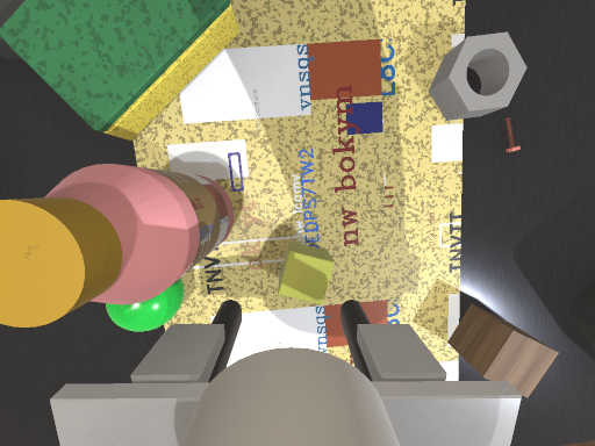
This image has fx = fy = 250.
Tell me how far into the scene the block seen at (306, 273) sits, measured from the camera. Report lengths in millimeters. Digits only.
143
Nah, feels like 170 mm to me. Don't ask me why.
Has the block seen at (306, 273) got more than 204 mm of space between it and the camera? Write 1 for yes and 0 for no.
0
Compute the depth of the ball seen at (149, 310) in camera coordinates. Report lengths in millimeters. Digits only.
132
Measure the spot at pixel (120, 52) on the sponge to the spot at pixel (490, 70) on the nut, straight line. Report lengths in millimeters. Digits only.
203
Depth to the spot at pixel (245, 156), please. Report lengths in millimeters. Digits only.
158
